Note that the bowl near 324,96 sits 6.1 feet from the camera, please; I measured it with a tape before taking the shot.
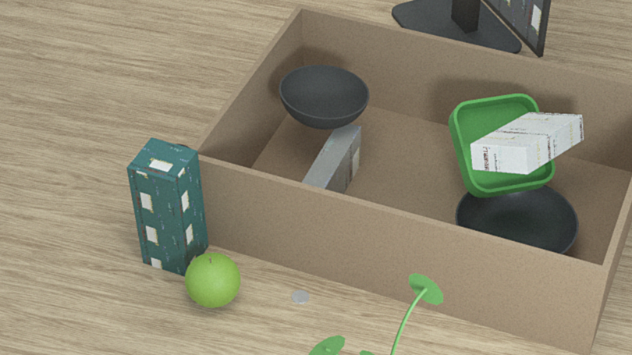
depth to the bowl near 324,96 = 6.1 feet.
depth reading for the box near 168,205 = 5.3 feet.
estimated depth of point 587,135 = 6 feet.
